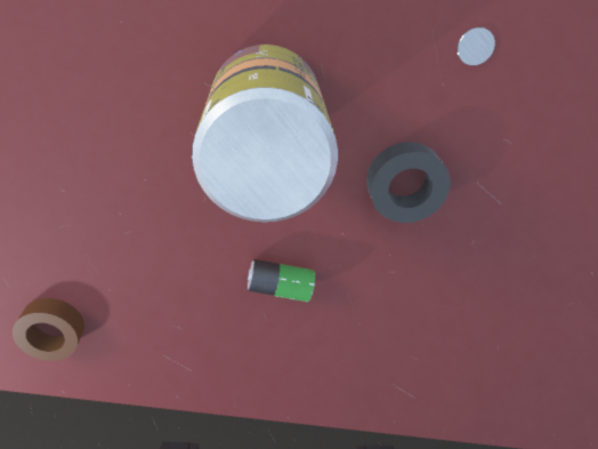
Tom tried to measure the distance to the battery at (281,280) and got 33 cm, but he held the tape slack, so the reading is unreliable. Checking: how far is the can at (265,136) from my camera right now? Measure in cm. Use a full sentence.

Seen from the camera, the can at (265,136) lies at a depth of 24.9 cm.

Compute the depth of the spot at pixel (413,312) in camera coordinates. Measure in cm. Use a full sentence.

The z-distance from the camera to the spot at pixel (413,312) is 45.6 cm.

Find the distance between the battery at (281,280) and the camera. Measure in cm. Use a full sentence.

The battery at (281,280) is at a depth of 40.2 cm.

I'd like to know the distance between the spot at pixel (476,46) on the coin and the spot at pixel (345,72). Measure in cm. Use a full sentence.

The spot at pixel (476,46) on the coin and the spot at pixel (345,72) are 8.7 cm apart.

